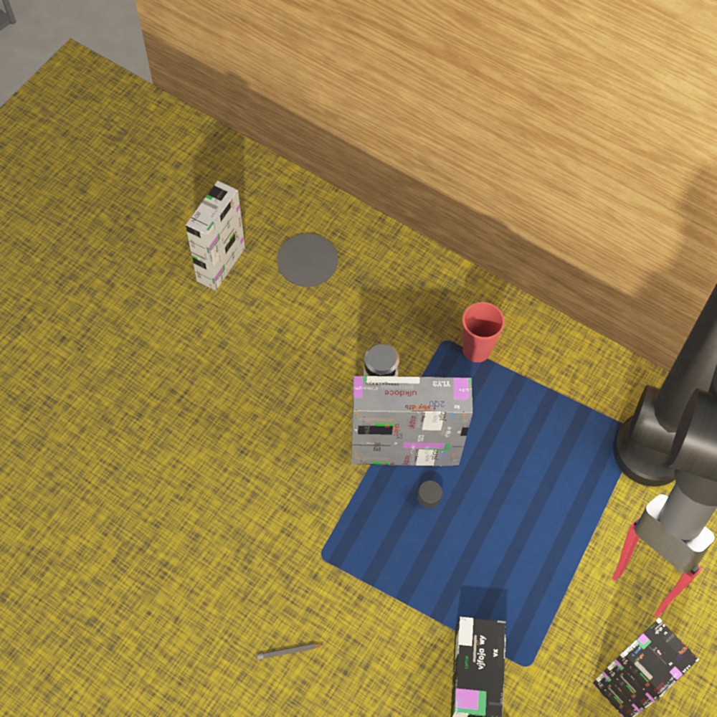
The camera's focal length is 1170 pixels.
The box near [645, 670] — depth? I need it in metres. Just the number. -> 1.51
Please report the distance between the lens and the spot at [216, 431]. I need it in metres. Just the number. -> 1.86
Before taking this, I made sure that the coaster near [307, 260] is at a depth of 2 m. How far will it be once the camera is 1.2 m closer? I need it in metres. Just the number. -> 0.8
